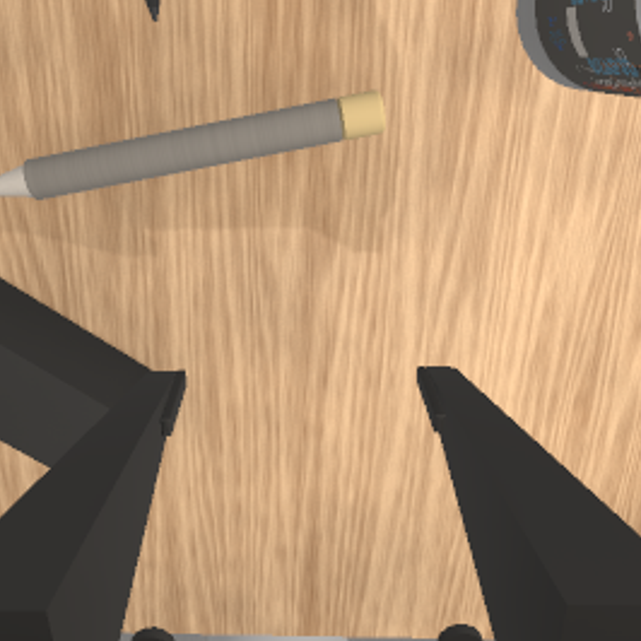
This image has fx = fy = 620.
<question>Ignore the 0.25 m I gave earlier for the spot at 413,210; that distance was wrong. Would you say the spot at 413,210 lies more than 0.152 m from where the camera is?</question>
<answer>Yep.</answer>
